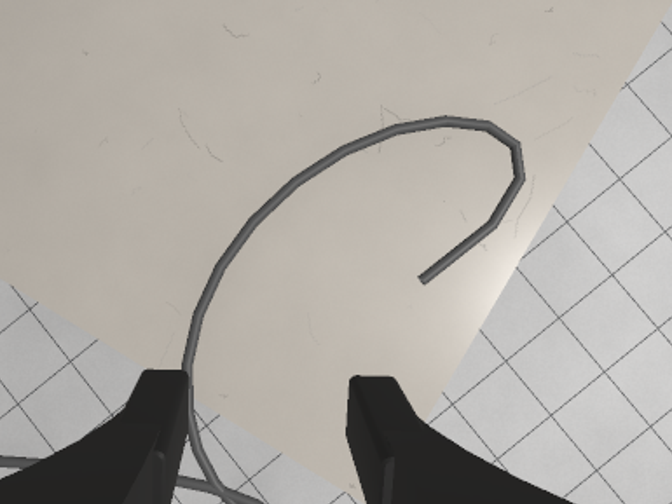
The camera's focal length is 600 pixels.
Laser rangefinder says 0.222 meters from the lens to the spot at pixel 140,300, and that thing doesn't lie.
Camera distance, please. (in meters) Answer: 0.222 meters.
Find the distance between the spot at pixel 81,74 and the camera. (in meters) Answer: Around 0.225 meters.
